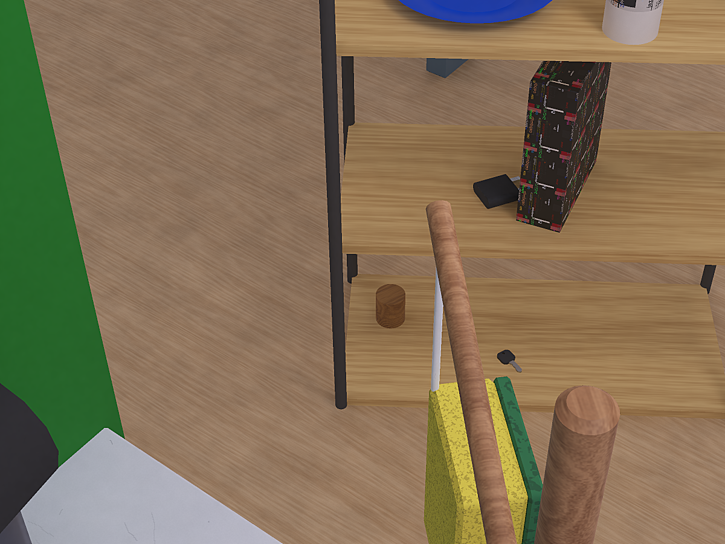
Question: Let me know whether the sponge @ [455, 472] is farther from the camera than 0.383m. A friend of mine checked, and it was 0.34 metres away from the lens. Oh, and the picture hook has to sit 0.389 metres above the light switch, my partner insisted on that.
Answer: no

